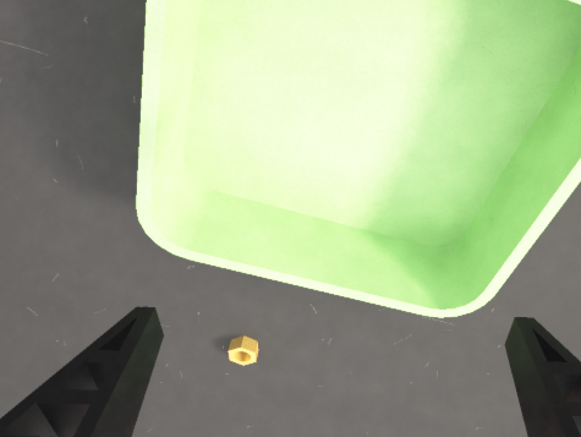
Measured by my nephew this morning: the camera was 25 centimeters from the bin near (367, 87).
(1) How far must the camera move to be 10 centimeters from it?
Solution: 15 centimeters
